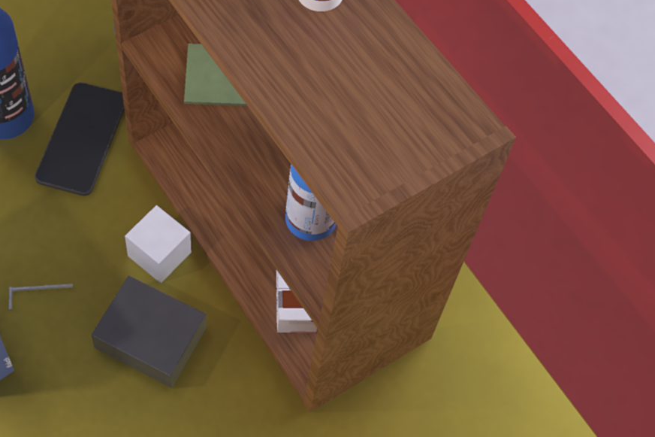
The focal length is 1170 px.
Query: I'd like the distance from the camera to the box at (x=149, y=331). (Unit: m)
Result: 1.34 meters
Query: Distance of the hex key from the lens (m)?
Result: 1.41 meters
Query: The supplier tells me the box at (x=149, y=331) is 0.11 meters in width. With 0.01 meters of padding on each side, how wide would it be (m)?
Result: 0.13 meters
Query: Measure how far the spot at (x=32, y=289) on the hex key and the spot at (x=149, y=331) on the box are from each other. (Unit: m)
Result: 0.17 meters
